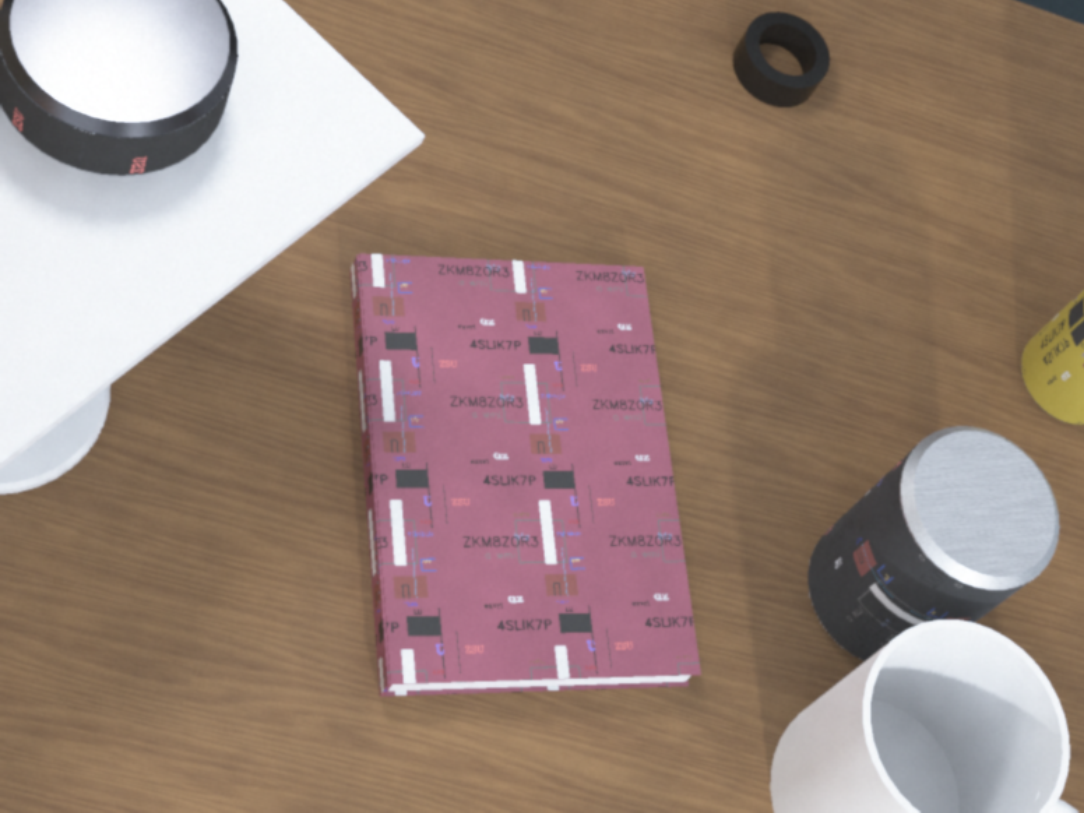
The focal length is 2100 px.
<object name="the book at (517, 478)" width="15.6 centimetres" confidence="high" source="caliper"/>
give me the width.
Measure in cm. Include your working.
True span ≈ 15.6 cm (from the question)
There's nothing to calculate: the width is 15.6 cm.
